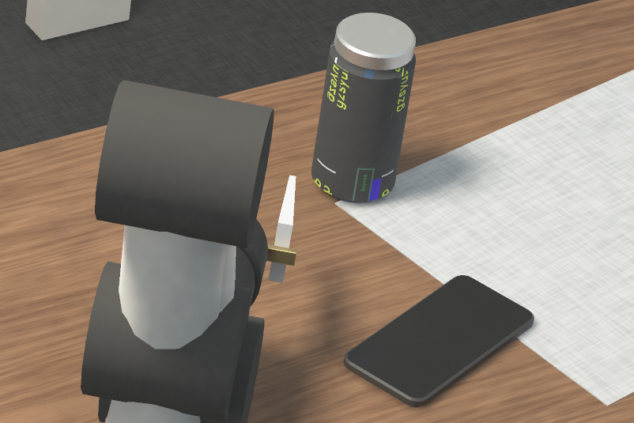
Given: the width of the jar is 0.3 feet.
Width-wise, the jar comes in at 0.3 feet.
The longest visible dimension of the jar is 0.7 feet.
